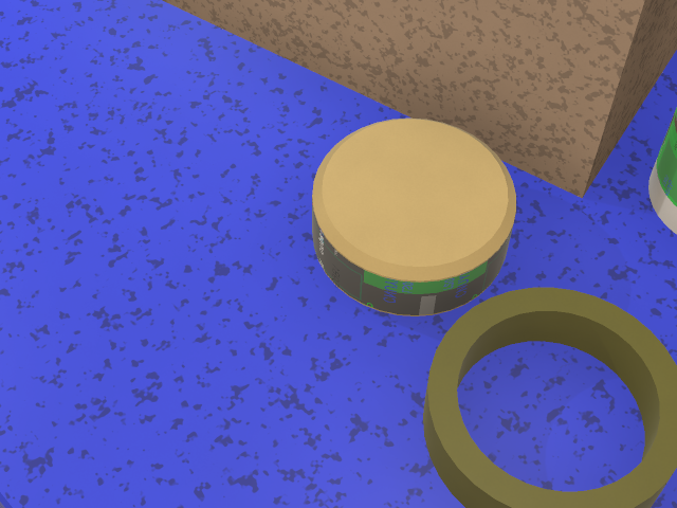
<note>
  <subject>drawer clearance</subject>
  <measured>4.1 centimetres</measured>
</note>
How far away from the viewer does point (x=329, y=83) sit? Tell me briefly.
55 centimetres, roughly.

